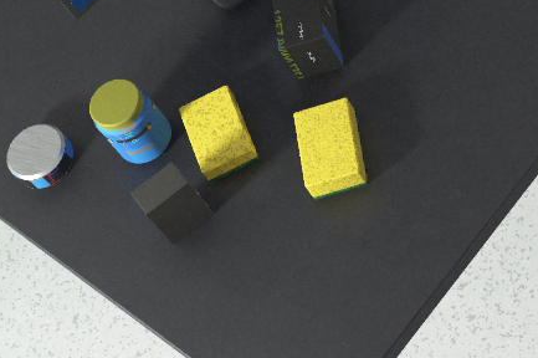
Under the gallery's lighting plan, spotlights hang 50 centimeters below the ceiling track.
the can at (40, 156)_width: 8 centimeters.
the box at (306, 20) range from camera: 255 centimeters.
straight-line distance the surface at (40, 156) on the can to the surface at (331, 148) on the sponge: 41 centimeters.
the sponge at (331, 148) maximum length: 12 centimeters.
